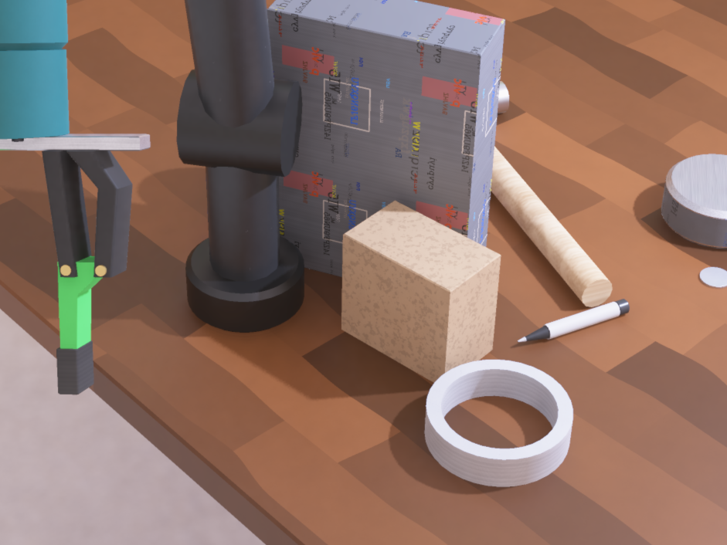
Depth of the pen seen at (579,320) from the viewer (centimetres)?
about 114.4 centimetres
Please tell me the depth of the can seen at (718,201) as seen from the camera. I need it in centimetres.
about 121.9 centimetres
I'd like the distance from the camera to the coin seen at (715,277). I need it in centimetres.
about 119.9 centimetres
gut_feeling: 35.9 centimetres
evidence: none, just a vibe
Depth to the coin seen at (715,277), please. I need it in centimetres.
about 119.9 centimetres
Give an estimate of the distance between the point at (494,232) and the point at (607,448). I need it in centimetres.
about 24.2 centimetres
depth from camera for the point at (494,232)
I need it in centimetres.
about 124 centimetres
